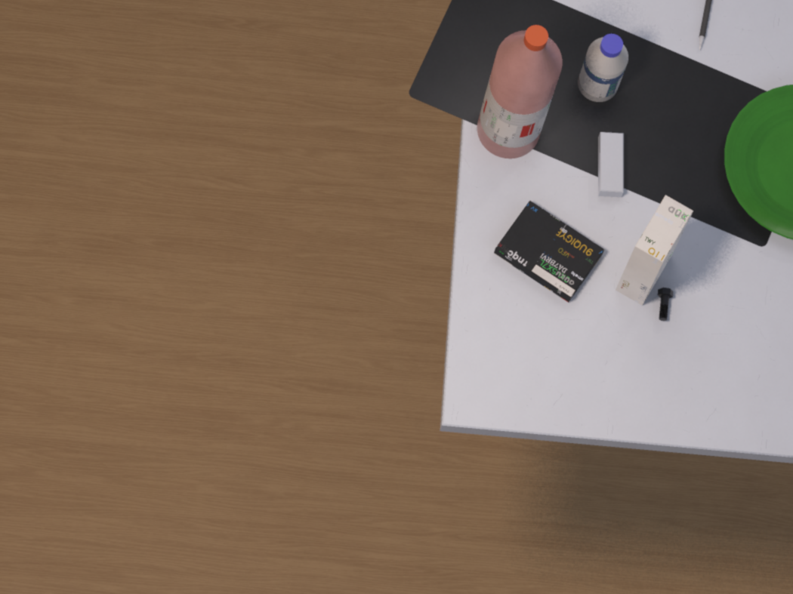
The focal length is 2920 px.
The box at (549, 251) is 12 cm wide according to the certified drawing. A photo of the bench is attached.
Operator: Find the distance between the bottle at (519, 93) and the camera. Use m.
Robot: 3.74m.
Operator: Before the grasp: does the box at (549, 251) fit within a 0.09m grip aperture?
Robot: No.
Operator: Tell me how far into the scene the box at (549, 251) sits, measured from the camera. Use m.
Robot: 3.88m.
